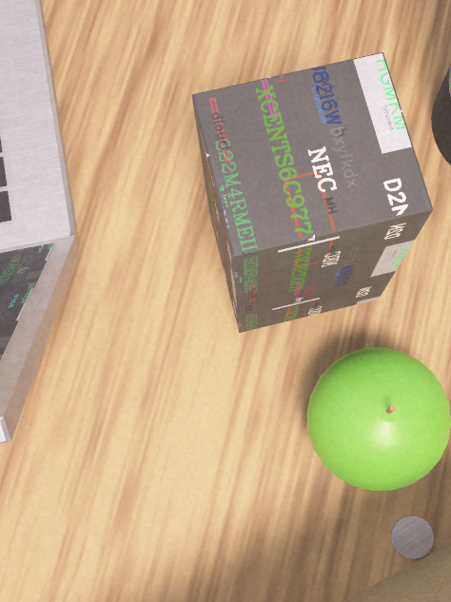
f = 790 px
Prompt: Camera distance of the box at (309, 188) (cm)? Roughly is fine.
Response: 28 cm

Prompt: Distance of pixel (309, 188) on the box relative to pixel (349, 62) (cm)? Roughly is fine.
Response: 5 cm

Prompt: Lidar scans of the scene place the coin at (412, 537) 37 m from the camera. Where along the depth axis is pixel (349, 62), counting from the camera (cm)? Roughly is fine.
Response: 29 cm

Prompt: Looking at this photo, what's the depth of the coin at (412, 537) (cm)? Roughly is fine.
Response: That 37 m doesn't fit this picture. I'd estimate 37 cm.

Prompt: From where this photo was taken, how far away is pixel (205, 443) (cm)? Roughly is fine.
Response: 39 cm

